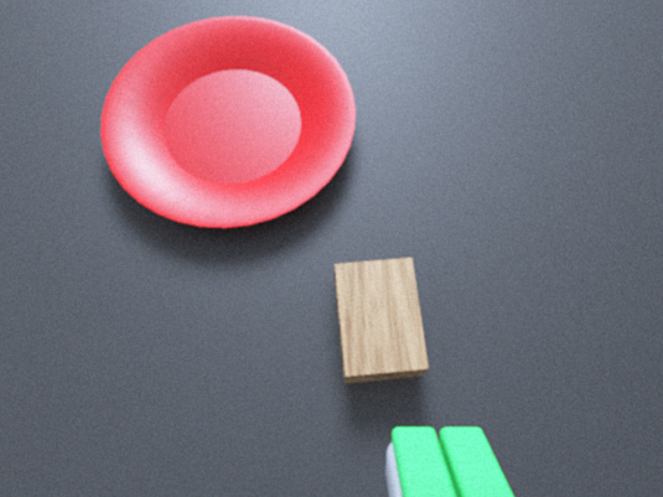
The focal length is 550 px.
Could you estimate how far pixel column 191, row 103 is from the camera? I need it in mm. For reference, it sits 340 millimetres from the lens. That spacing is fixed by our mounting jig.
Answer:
340 millimetres.
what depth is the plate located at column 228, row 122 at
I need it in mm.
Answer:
The depth is 335 millimetres.
